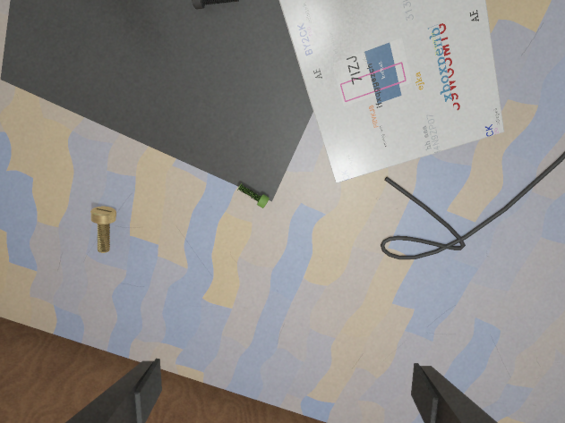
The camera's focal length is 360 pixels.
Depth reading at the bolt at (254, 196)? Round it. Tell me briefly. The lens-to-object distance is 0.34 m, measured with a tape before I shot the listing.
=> The depth is 0.34 m.
